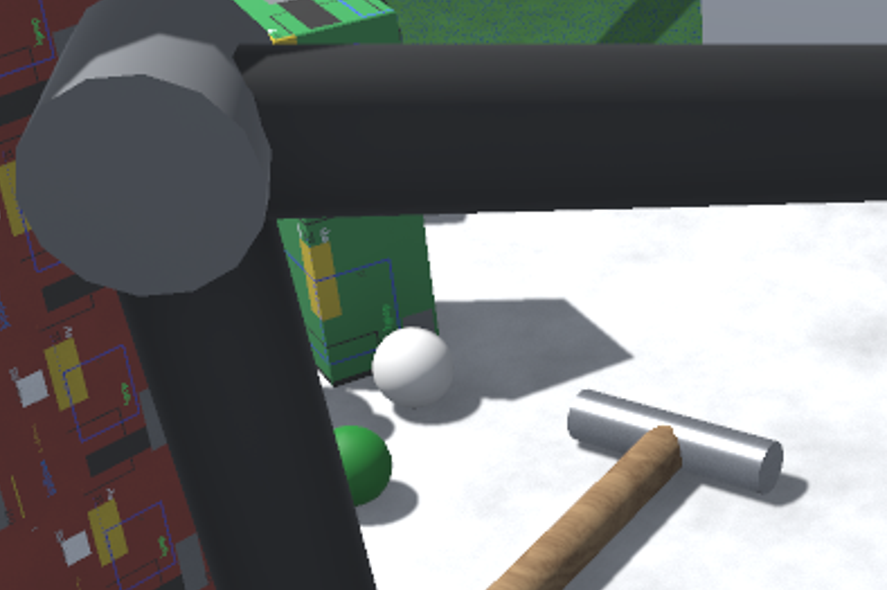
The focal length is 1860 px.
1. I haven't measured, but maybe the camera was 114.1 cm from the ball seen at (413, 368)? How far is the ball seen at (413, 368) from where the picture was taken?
96.5 cm.
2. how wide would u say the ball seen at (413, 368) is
4.1 cm.
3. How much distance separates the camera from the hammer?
86.4 cm.
